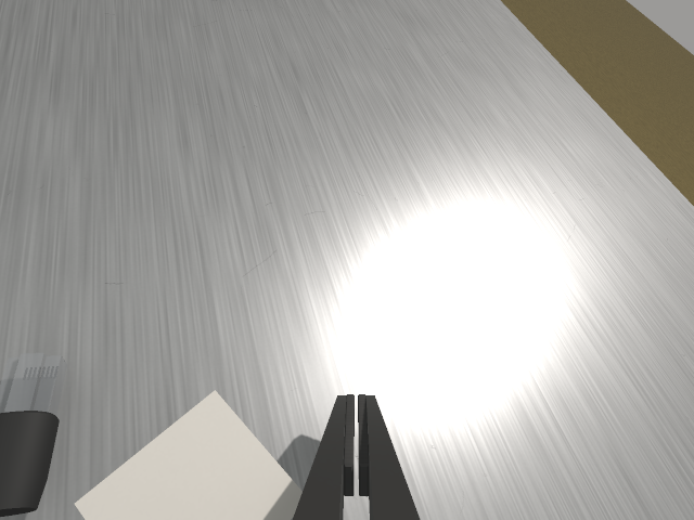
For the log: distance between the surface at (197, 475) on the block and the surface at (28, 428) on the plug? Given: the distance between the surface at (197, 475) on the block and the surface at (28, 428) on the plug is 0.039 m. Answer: 0.039 m.
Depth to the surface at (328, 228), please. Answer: 0.15 m.
